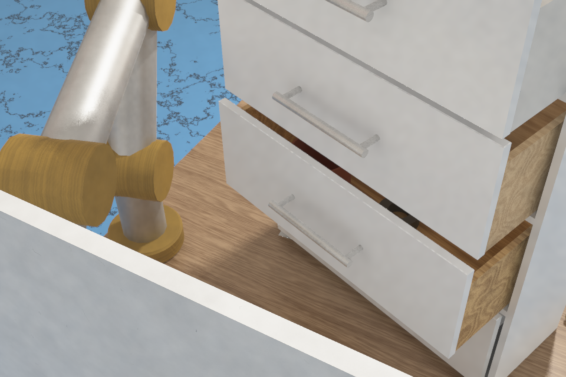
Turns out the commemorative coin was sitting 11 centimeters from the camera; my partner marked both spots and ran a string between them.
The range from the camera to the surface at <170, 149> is 120 centimeters.
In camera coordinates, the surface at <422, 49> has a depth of 70 centimeters.
